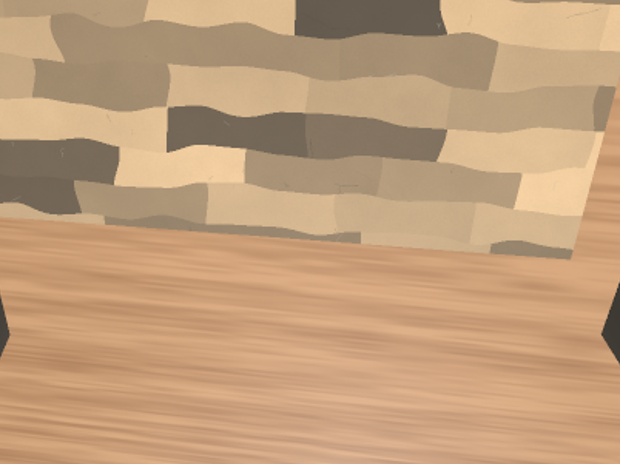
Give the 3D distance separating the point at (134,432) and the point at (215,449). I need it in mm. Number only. 48
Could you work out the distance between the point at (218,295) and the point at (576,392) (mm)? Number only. 191
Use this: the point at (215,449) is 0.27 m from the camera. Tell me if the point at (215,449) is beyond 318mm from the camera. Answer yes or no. no
